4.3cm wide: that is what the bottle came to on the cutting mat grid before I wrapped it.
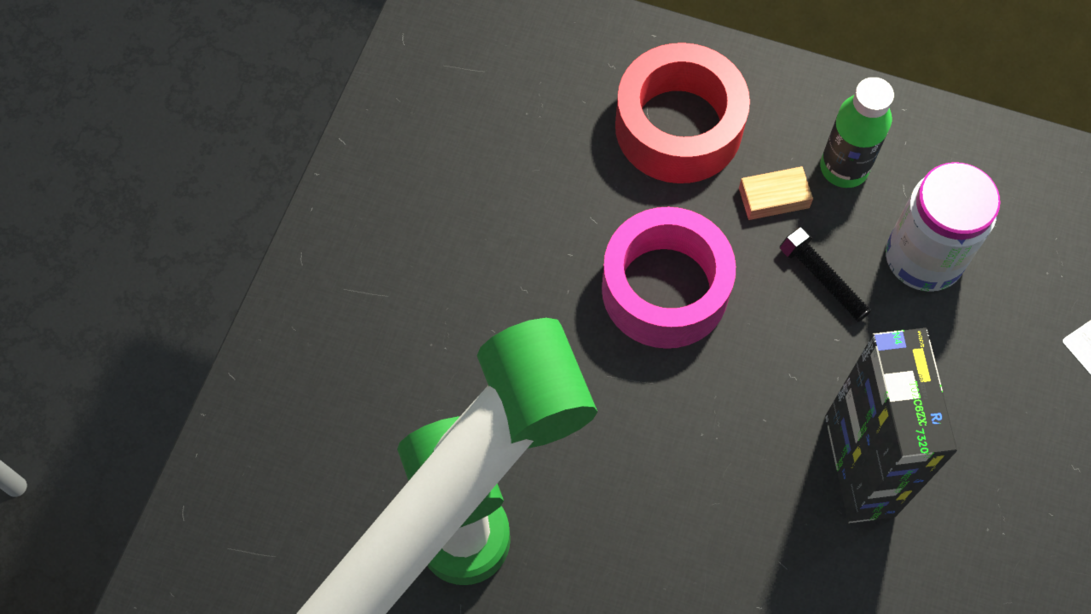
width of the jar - 6.7cm
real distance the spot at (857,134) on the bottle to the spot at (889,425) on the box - 29.2cm
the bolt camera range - 117.4cm
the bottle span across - 4.3cm
